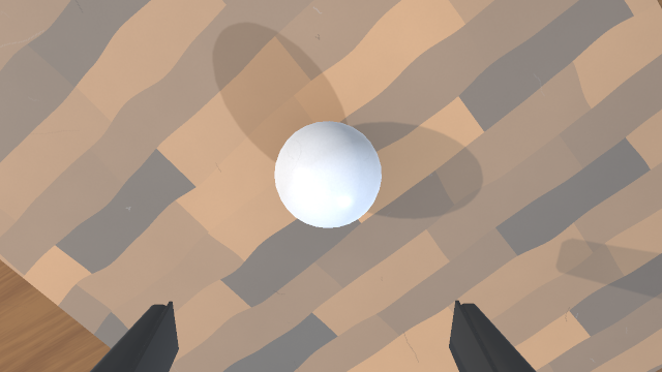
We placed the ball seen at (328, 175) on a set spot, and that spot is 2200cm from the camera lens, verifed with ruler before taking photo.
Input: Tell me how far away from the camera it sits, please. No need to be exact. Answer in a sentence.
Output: That 2200cm doesn't fit this picture. I'd estimate 14cm.
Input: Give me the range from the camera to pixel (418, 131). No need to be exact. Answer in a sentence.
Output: The camera is 18cm from pixel (418, 131).
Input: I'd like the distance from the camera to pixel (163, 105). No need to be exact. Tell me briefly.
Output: Close to 18cm.
